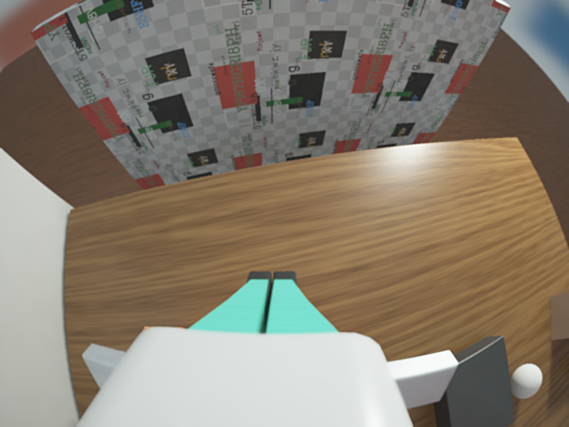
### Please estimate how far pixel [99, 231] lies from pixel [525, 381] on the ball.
approx. 519 mm

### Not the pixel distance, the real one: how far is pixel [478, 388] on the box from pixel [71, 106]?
approx. 2660 mm

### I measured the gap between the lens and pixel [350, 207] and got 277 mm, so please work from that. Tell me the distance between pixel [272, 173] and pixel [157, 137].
approx. 277 mm

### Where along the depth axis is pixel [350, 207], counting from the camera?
277 mm

